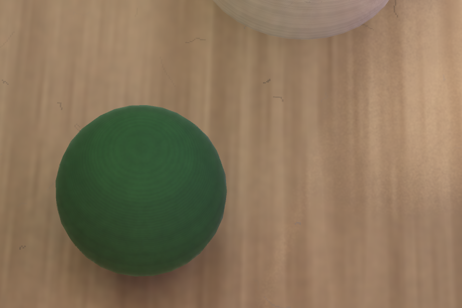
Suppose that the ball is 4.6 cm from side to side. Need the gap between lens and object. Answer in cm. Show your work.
Physical size = 4.6 cm, as given
Opposite edges: (55, 190), (226, 190)
Size in pixels = 226 - 55 = 171 px
Focal length ≈ 1470 px
Depth = focal length · physical size / size in pixels = 1470 · 4.6 / 171 = 39.5 cm
